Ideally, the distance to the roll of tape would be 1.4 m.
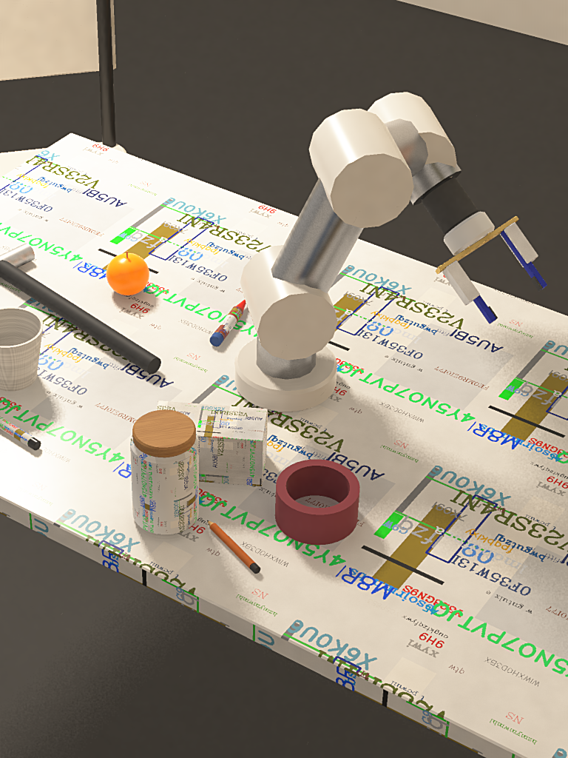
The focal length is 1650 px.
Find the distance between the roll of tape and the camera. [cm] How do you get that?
Real size ≈ 9.7 cm
Endpoints: (275, 499), (358, 504)
Size in the image = √((358 − 275)² + (504 − 499)²) = 83 px
Distance = focal length × real size / size in the image = 1650 × 9.7 / 83 = 192.8 cm
